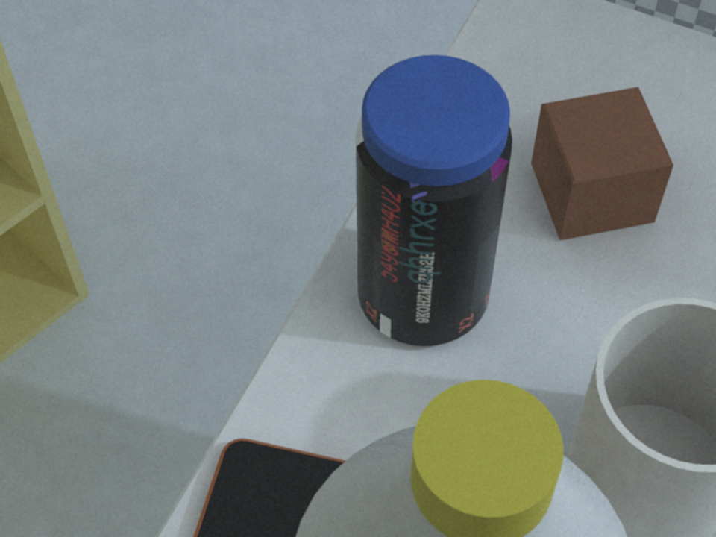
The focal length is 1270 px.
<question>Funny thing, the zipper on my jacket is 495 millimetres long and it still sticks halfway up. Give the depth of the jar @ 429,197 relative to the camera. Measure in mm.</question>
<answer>Roughly 516 millimetres.</answer>
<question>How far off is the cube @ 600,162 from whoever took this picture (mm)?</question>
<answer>Roughly 619 millimetres.</answer>
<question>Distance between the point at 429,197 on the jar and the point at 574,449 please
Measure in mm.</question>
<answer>Roughly 133 millimetres.</answer>
